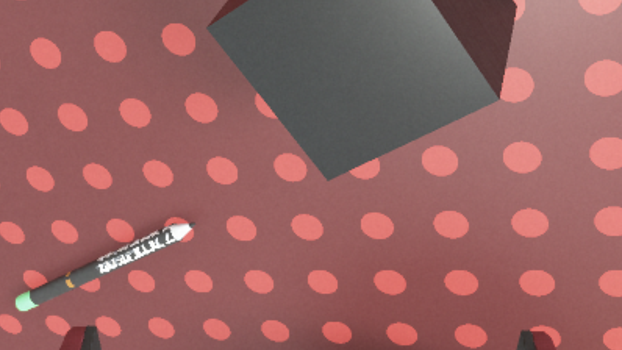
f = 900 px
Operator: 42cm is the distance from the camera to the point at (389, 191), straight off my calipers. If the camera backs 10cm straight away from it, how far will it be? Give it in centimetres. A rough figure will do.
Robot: That comes to 52cm.
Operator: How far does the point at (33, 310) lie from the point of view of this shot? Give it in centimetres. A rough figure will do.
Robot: That's 54cm.
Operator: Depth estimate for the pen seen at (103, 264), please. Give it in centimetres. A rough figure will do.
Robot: Depth: 49cm.
